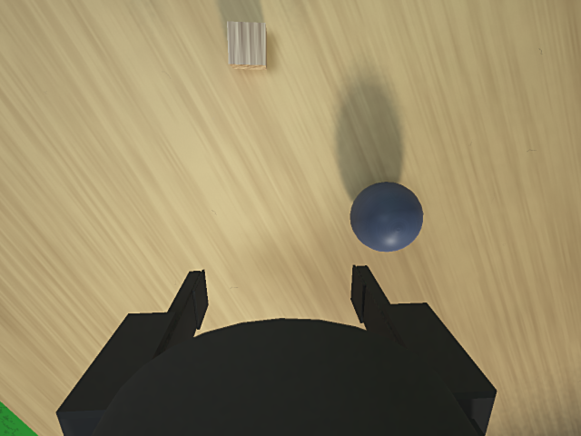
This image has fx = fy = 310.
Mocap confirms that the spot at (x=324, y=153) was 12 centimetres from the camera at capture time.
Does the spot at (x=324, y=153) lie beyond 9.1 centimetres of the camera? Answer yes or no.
Yes
